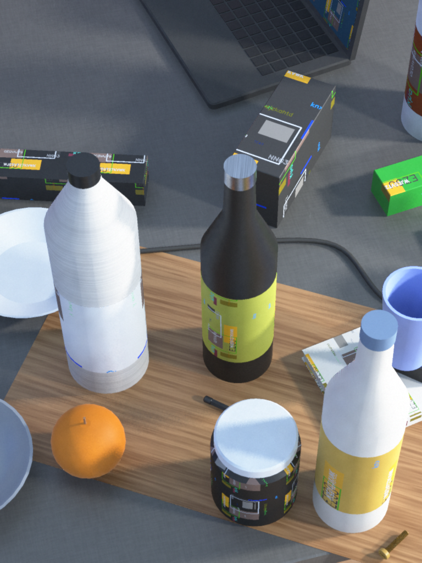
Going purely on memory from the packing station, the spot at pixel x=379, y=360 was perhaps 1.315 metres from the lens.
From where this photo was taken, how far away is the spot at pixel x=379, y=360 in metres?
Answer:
1.037
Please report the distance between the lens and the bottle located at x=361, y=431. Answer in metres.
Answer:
1.088
